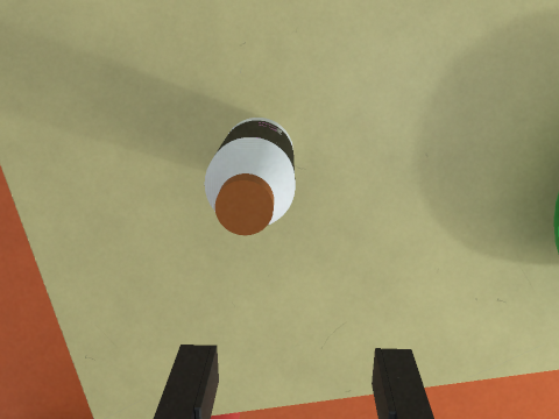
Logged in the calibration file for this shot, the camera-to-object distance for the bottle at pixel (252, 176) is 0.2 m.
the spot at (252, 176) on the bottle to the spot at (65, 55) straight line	0.154 m
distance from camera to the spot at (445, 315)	0.331 m
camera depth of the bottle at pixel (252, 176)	0.2 m
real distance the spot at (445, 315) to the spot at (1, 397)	1.339 m
